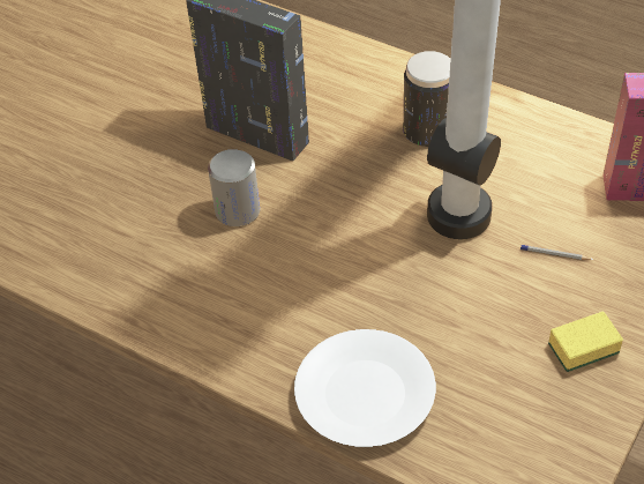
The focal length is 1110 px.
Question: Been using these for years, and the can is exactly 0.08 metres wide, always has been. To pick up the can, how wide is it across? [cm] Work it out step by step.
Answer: True span ≈ 8.0 cm (your figure)
No estimate is needed, so the answer is 8.0 cm.
